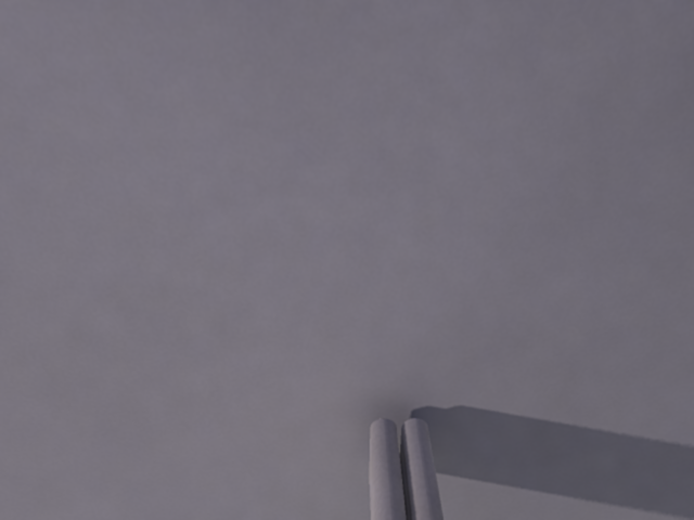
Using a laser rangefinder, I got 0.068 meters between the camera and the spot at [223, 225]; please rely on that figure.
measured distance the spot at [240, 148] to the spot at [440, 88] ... 0.025 meters
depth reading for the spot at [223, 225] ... 0.068 meters
